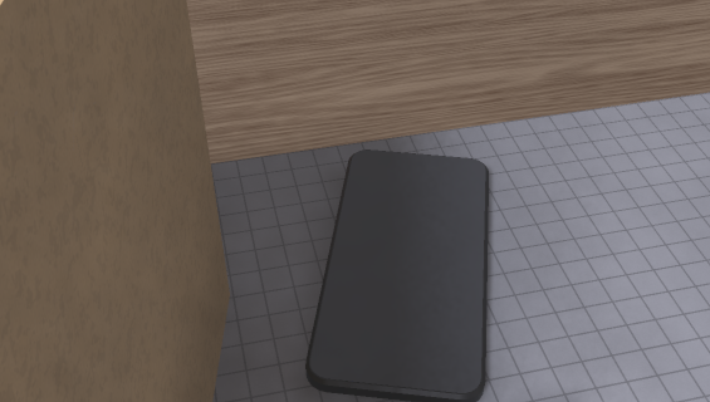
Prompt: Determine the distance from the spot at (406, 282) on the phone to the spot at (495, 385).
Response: 6.2 cm

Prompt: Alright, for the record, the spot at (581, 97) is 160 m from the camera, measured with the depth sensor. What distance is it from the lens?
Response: Roughly 164.6 cm. The 160 m figure must have the wrong number or unit.

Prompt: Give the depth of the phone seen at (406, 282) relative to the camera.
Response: 37.7 cm

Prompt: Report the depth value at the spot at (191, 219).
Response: 29.3 cm

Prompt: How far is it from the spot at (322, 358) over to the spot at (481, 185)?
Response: 13.6 cm

